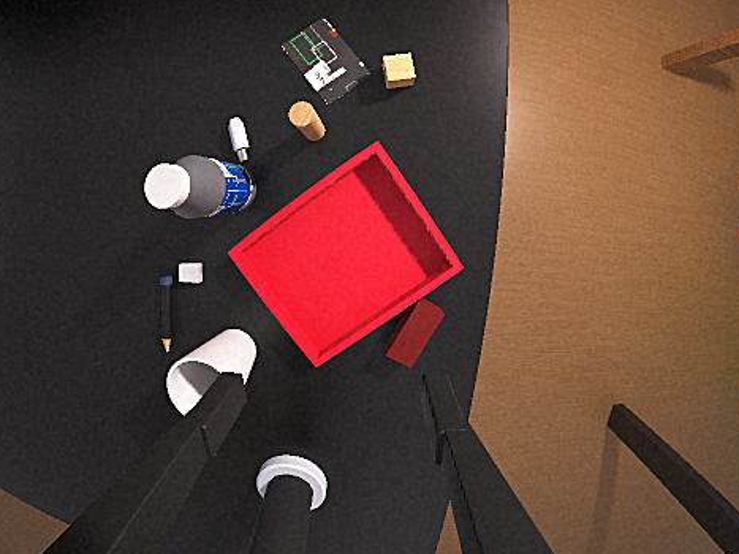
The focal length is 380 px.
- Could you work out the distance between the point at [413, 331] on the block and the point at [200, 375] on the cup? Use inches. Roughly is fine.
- 9 in
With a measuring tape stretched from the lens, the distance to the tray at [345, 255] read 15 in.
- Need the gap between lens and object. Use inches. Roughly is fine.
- That's 15 in.
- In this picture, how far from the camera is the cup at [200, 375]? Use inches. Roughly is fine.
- The camera is 14 in from the cup at [200, 375].
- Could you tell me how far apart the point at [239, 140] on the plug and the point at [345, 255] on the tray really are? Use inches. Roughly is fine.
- It comes to 6 in.
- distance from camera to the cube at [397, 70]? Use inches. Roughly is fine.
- 13 in.
